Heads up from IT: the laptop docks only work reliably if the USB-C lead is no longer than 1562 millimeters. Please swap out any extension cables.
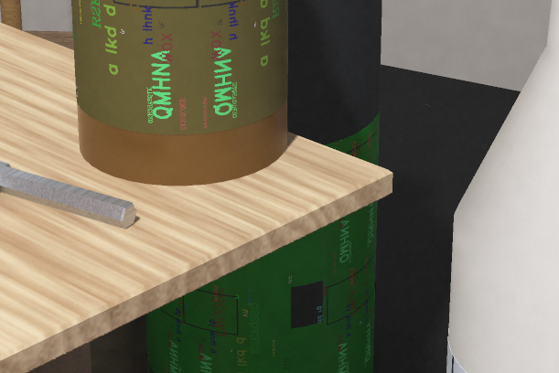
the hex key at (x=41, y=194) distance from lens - 437 millimeters
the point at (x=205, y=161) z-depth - 449 millimeters
